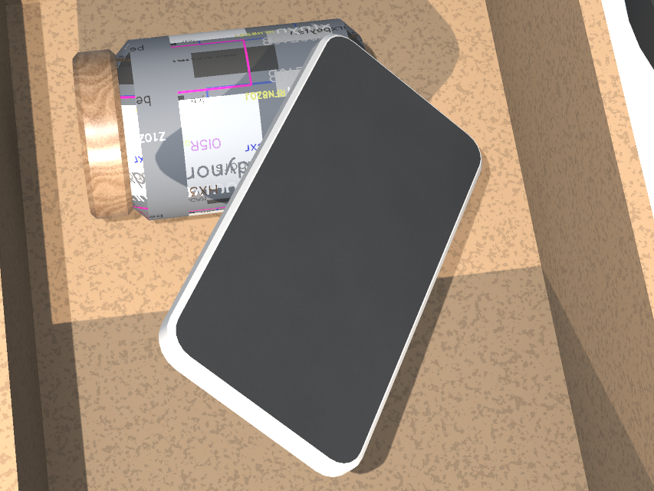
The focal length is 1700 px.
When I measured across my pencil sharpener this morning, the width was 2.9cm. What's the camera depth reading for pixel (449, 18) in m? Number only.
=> 0.664
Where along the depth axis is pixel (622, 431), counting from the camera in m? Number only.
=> 0.542
